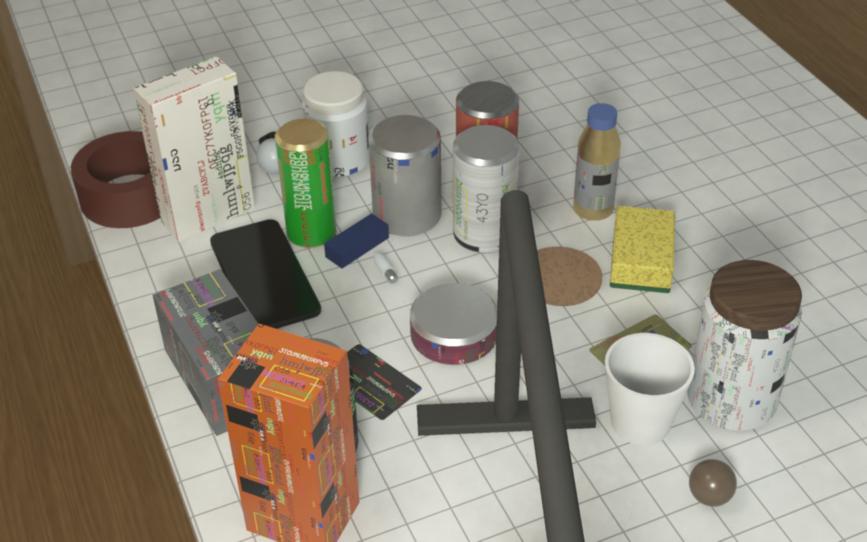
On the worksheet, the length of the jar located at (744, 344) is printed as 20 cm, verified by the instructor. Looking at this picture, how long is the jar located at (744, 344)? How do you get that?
Physical size ≈ 20.0 cm (given)
So the length is 20.0 cm.
